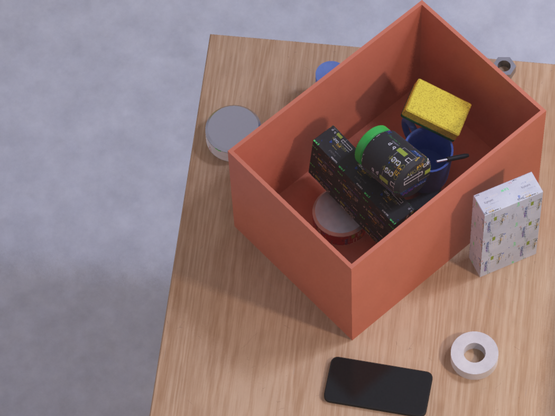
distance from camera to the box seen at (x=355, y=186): 386 cm
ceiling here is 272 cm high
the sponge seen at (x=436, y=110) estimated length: 9 cm
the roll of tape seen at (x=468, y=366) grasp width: 7 cm
